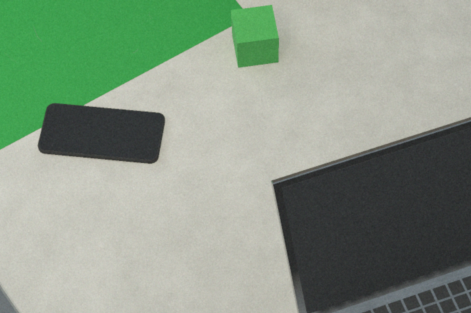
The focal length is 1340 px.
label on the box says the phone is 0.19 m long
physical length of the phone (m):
0.19
